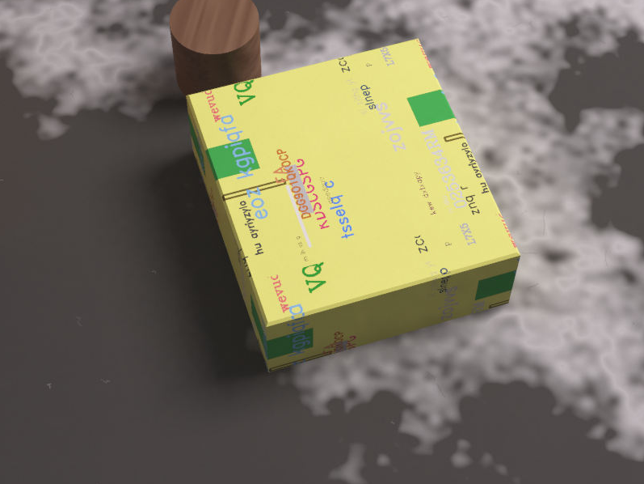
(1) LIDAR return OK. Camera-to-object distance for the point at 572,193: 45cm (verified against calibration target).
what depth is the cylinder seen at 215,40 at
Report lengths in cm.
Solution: 44.7
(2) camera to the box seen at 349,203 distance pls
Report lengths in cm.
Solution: 41
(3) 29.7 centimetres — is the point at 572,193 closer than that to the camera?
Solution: no
